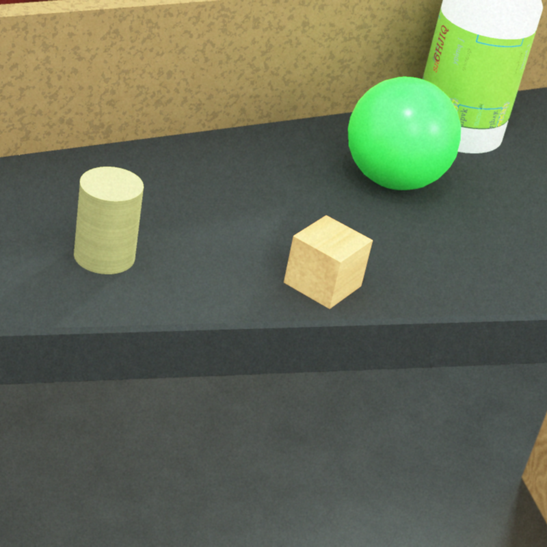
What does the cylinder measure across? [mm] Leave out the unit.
26
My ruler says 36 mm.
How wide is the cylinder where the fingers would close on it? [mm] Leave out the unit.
36
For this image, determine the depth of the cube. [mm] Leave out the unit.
745
